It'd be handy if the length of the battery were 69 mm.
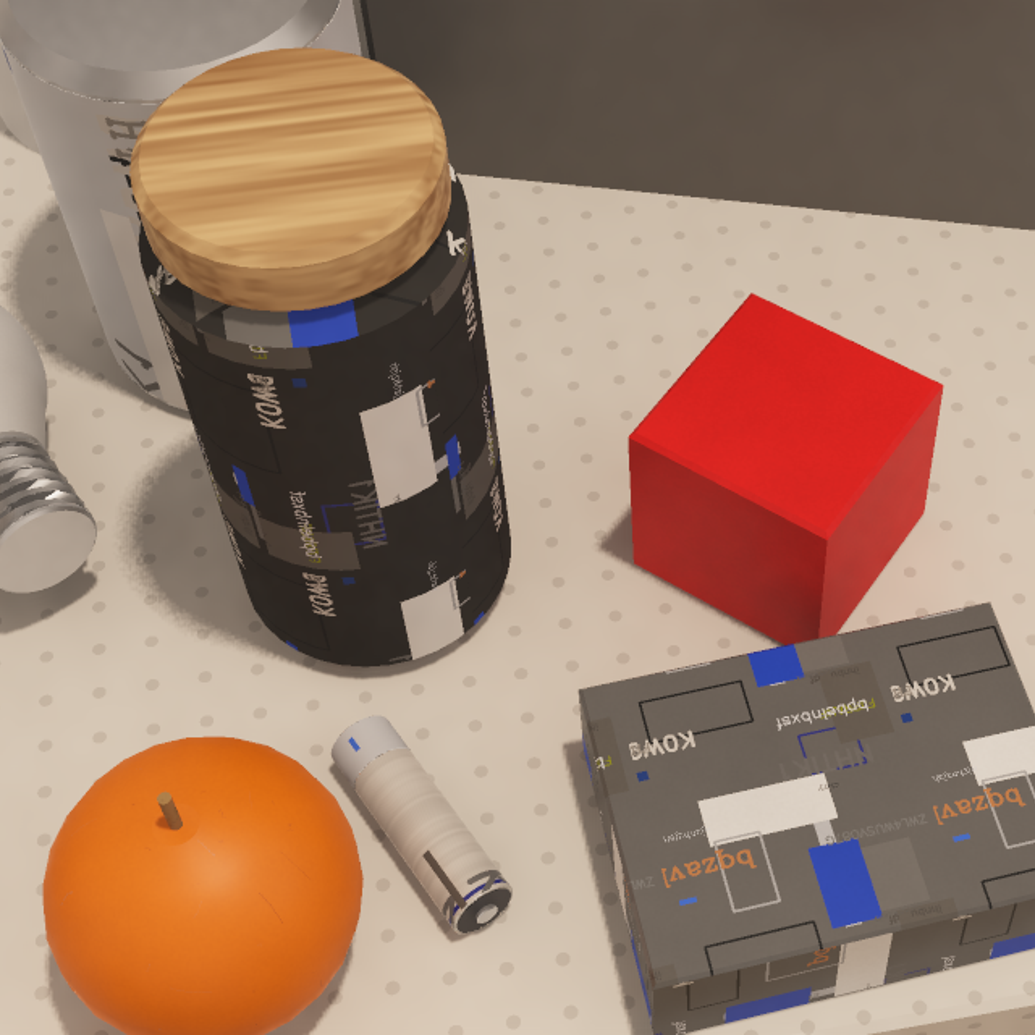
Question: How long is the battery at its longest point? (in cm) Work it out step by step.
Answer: Depth ≈ 41.9 cm
Edge pixels: (352, 725), (491, 921)
Span in the image = √((491 - 352)² + (921 - 725)²) = 240 px
Focal length ≈ 2020 px
True span = depth × span in the image / focal length = 41.9 × 240 / 2020 = 5.0 cm
